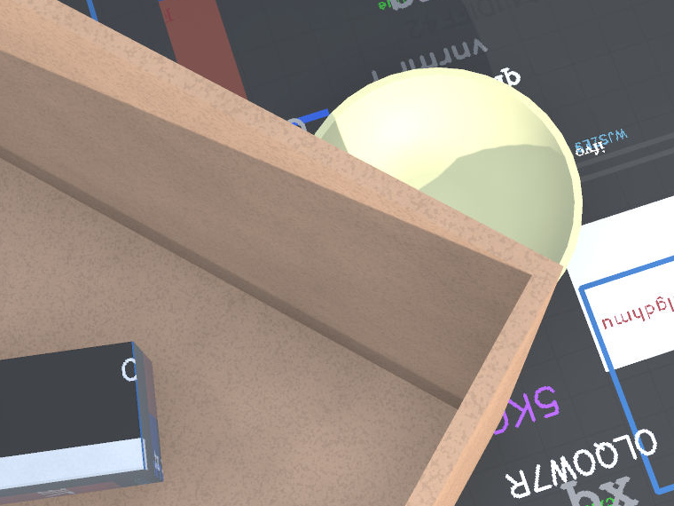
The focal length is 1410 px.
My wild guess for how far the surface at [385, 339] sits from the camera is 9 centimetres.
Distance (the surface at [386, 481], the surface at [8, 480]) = 14 centimetres.
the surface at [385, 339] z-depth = 48 centimetres.
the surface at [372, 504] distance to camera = 52 centimetres.
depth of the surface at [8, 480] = 49 centimetres.
